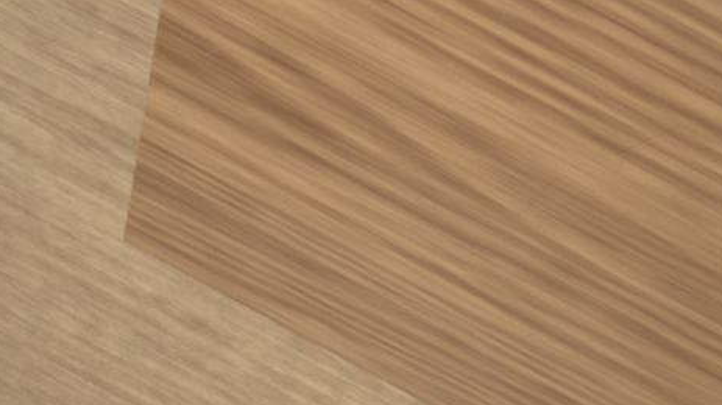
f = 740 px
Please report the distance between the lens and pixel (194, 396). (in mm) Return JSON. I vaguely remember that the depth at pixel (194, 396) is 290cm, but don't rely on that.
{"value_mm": 2080}
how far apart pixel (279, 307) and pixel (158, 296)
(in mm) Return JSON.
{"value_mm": 1404}
